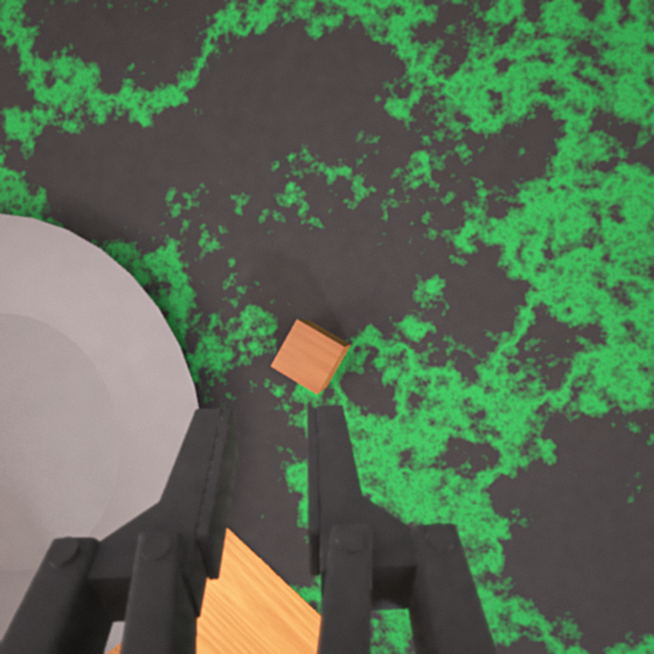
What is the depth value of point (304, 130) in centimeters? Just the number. 23.1
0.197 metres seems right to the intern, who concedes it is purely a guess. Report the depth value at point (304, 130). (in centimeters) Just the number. 23.1
